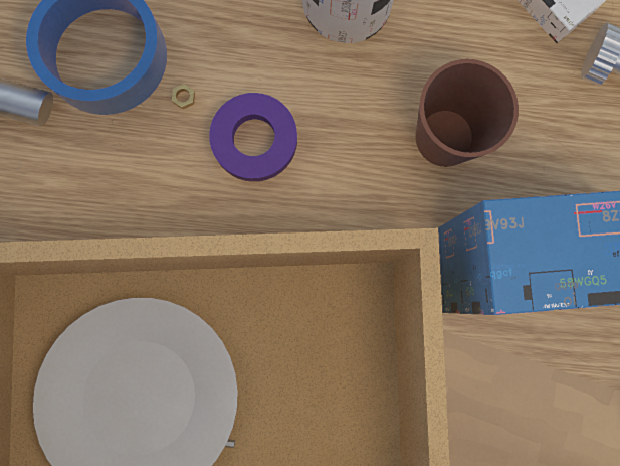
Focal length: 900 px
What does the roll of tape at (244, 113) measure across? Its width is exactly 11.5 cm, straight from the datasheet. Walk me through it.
Actual span: about 11.5 cm, as given
No estimate is needed, so the answer is 11.5 cm.
